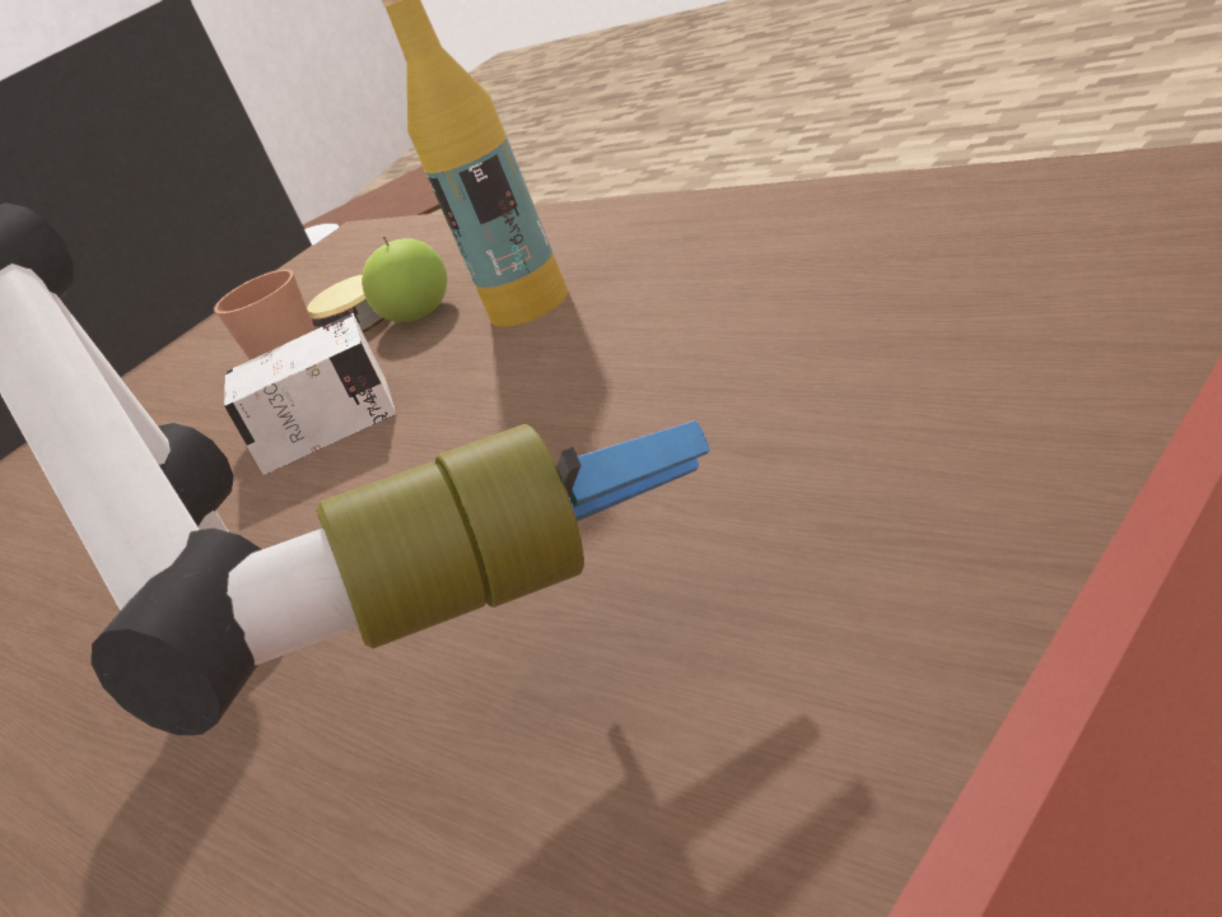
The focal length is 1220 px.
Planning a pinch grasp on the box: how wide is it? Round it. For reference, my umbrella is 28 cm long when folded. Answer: about 13 cm
